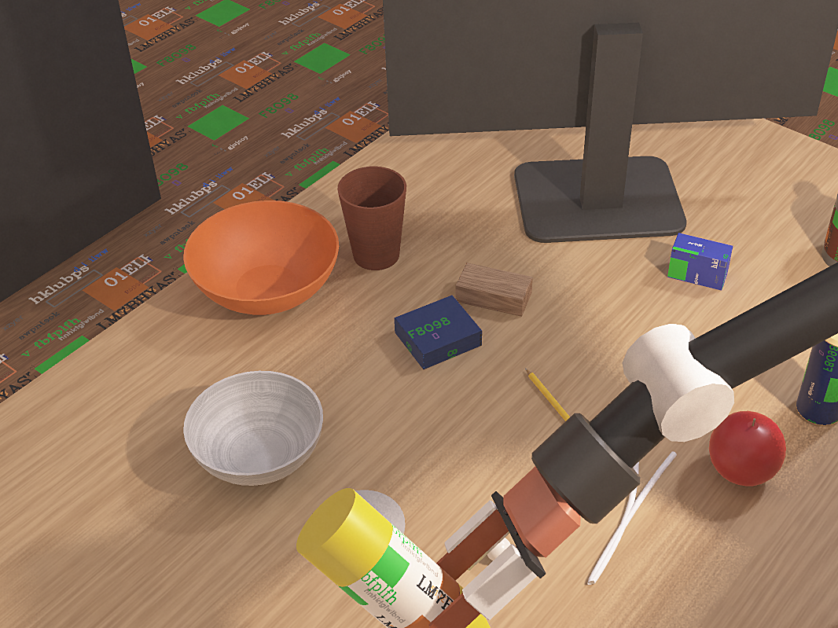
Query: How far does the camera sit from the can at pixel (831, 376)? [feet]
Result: It's about 4.4 feet away.
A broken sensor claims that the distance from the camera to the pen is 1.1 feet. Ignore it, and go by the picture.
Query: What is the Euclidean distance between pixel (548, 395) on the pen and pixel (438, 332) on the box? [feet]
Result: approx 0.5 feet
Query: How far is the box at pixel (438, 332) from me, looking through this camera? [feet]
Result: Close to 4.8 feet.
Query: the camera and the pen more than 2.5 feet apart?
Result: Yep
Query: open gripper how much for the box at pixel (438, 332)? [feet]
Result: About 0.3 feet across.
